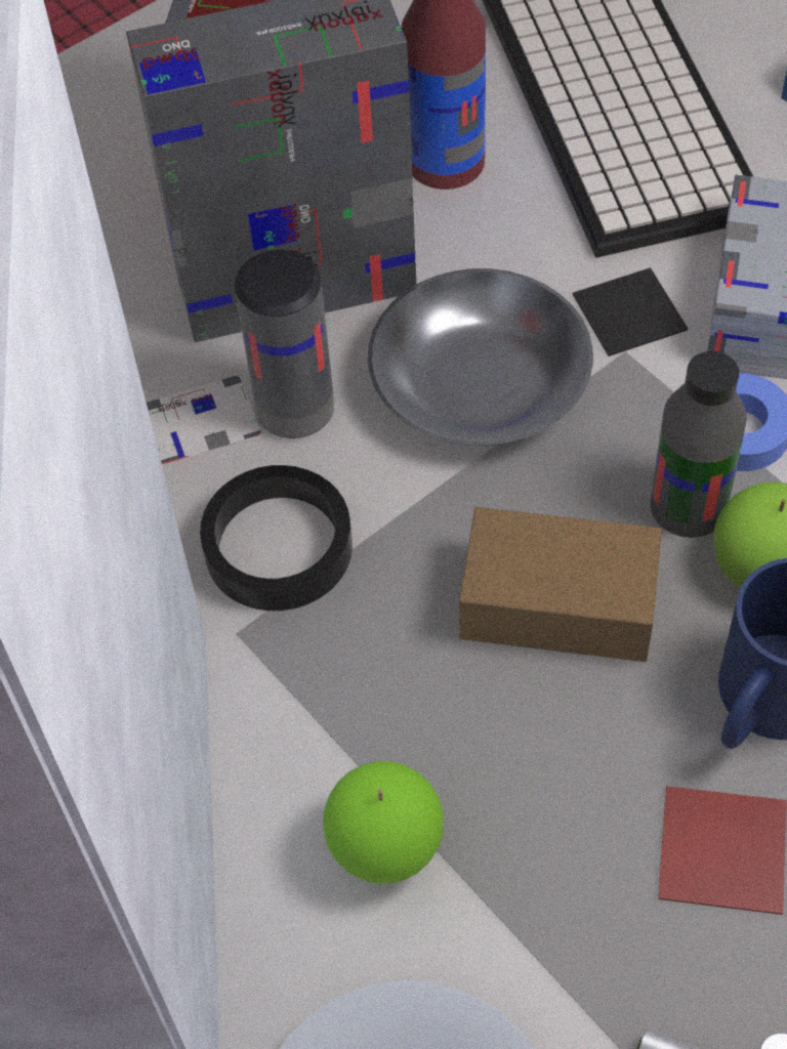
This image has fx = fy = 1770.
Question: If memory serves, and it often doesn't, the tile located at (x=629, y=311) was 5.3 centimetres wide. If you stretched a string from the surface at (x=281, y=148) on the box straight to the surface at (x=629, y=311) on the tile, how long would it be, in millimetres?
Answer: Approximately 279 millimeters

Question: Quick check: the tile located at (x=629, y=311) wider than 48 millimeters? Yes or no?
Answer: Yes

